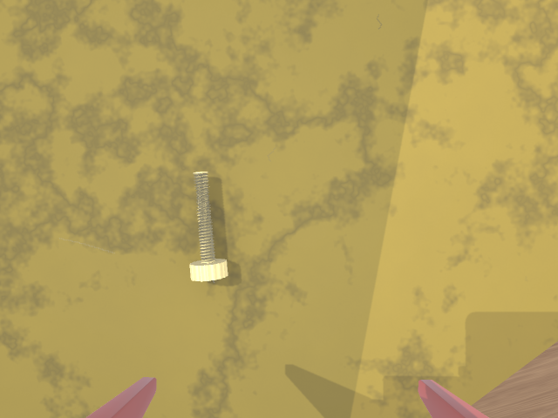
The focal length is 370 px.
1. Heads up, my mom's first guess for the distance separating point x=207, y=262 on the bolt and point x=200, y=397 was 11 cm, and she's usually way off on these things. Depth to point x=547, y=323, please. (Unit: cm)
20.1 cm
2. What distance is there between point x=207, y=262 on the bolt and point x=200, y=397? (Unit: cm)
8 cm
